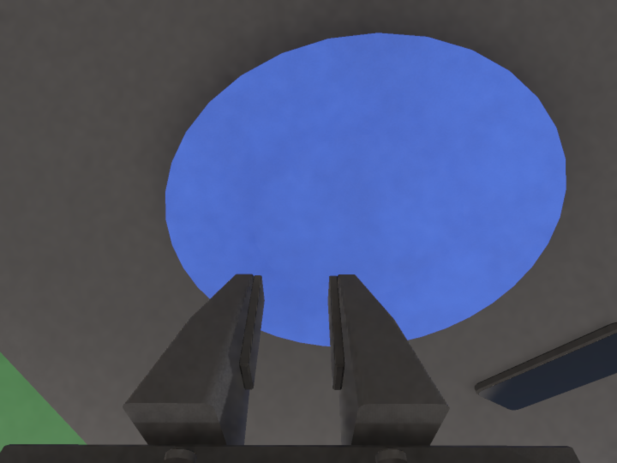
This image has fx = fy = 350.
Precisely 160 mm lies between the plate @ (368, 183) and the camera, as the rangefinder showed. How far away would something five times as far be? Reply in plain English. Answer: Going by the figure you gave, it's 800 mm.
